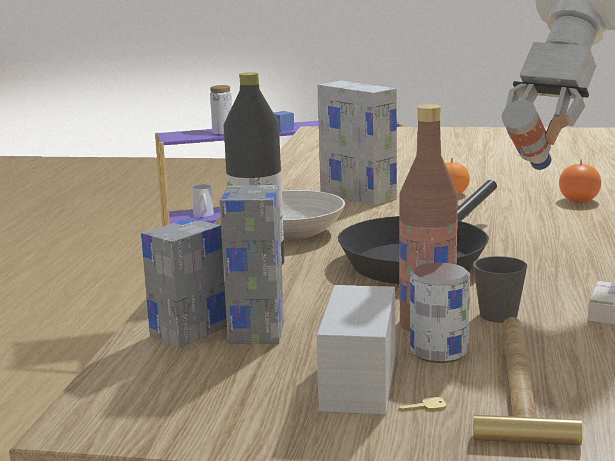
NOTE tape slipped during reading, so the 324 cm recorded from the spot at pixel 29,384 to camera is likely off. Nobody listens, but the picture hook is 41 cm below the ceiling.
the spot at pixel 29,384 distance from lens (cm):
322
